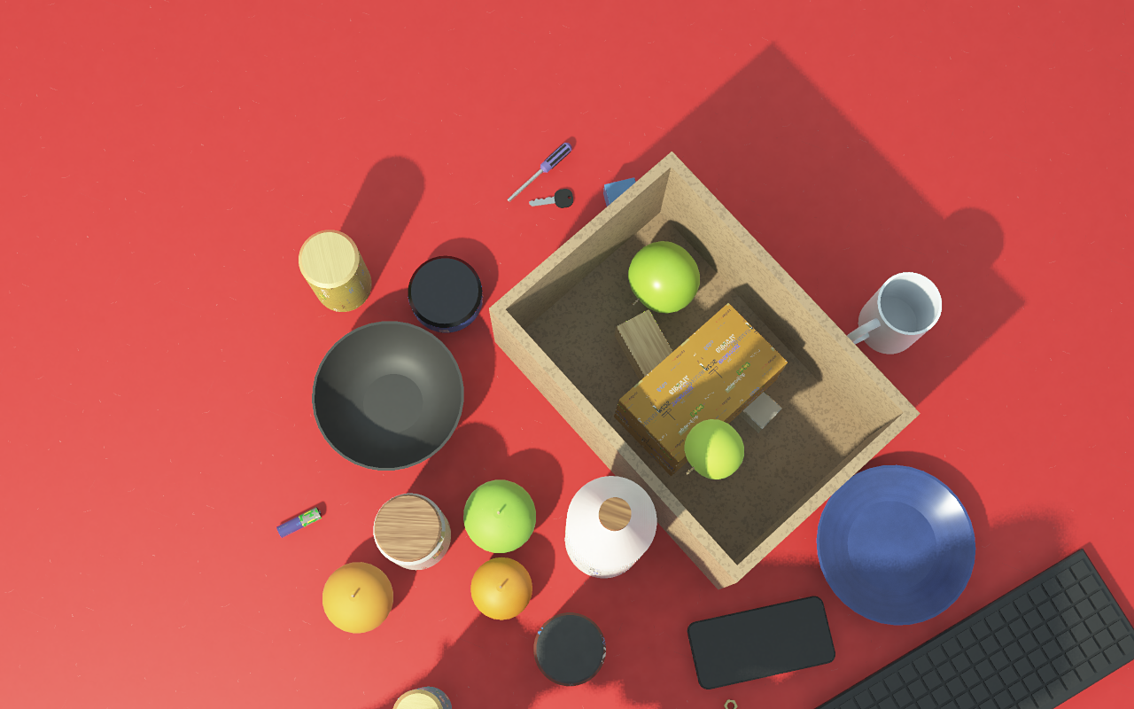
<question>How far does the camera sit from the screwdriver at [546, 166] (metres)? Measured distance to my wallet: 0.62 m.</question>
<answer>1.74</answer>
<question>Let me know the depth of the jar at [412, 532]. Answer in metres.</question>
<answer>1.55</answer>
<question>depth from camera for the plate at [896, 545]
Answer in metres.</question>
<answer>1.67</answer>
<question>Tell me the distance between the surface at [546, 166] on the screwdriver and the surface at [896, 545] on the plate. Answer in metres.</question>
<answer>0.59</answer>
